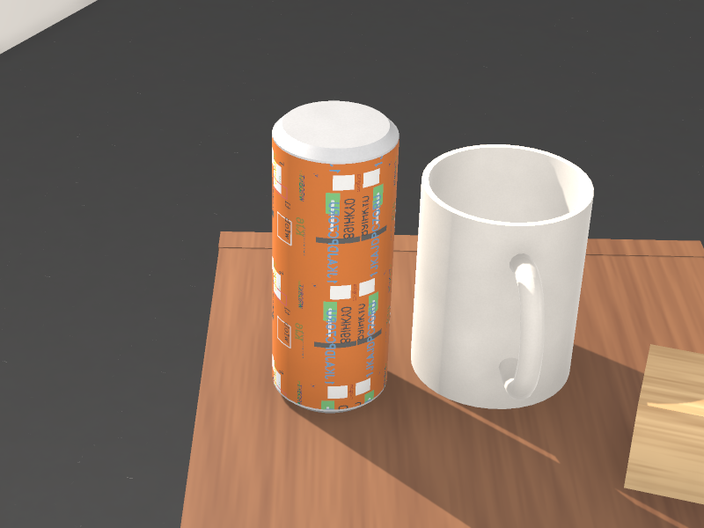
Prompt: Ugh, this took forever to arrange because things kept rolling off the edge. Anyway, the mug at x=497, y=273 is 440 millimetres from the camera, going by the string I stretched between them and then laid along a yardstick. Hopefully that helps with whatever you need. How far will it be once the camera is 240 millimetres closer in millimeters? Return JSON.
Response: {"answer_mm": 200}

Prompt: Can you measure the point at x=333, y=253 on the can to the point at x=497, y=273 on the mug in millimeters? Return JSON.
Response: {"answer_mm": 54}

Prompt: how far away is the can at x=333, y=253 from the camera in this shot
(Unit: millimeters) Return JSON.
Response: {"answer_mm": 427}

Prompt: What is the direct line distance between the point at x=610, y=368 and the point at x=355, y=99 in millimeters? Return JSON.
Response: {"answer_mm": 2477}

